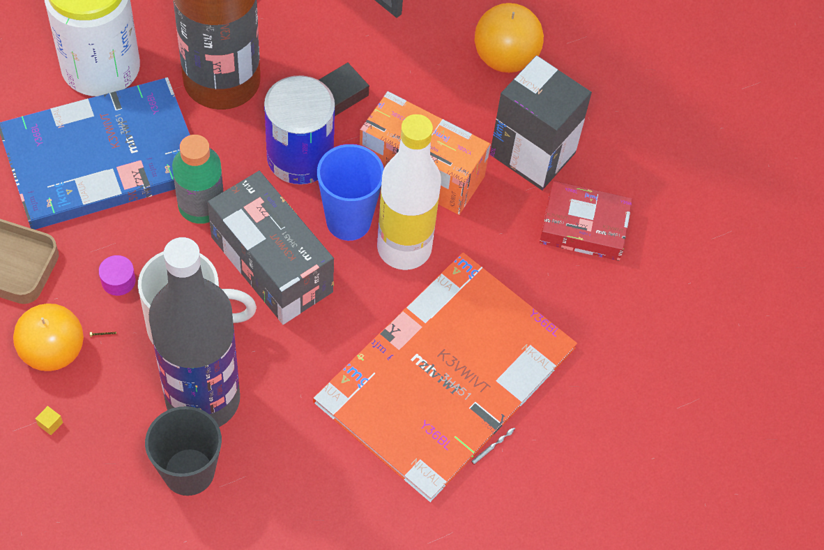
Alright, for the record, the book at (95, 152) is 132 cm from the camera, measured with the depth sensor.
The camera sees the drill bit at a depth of 124 cm.
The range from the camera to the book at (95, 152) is 132 cm.
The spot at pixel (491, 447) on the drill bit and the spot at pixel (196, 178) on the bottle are 32 cm apart.
